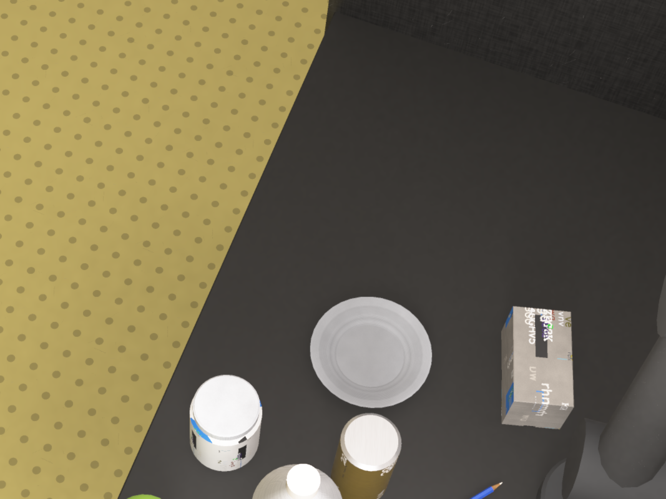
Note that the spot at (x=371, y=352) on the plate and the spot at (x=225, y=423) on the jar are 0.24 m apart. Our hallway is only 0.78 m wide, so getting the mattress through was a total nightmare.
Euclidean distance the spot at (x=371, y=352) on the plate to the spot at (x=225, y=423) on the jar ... 0.24 m
